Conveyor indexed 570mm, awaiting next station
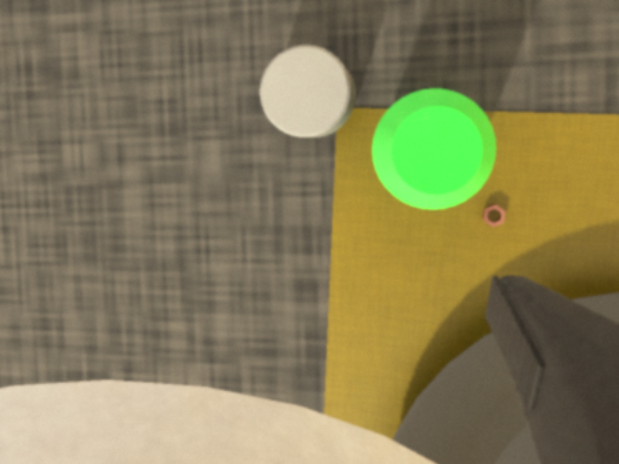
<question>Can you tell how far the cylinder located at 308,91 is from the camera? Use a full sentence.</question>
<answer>The z-distance from the camera to the cylinder located at 308,91 is 294mm.</answer>
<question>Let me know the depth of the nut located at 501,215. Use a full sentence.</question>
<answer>The camera sees the nut located at 501,215 at a depth of 317mm.</answer>
